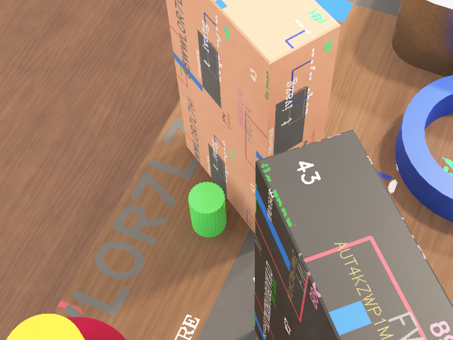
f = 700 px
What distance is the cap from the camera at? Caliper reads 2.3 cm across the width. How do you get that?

Real size: about 2.3 cm, as given
Opposite edges: (189, 211), (225, 208)
Size in pixels = sqrt((225 - 189)^2 + (211 - 208)^2) = 36 px
Depth = focal length * real size / size in pixels = 700 * 2.3 / 36 = 44.7 cm
